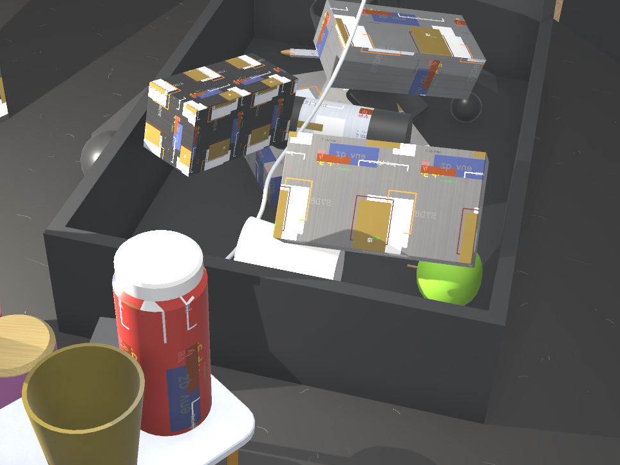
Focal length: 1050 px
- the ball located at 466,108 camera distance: 49.3 inches.
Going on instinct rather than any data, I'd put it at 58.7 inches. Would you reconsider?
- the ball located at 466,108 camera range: 49.3 inches.
